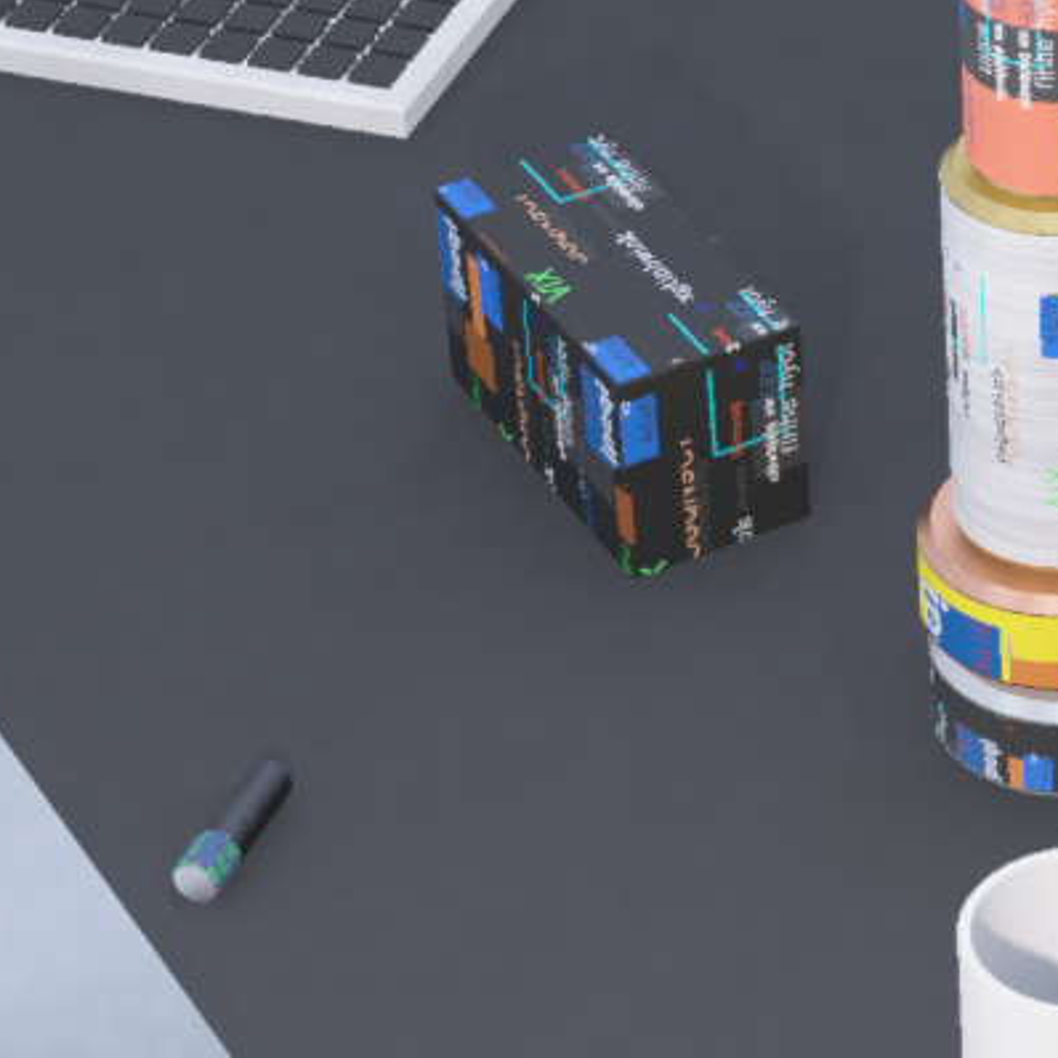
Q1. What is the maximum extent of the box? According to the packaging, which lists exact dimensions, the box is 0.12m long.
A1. 0.12m

